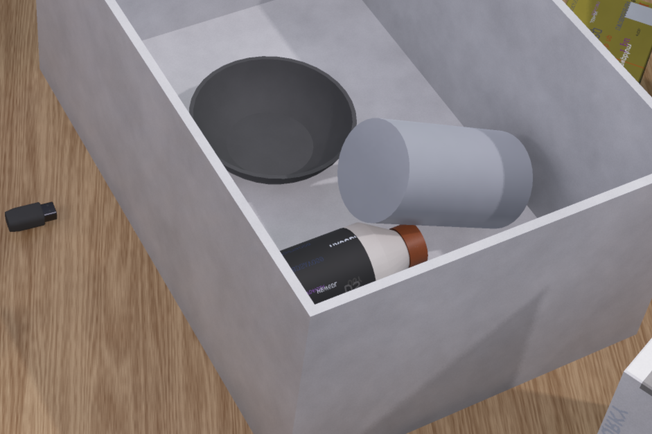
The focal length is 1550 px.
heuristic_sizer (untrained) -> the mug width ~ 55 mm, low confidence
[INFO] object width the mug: 64 mm
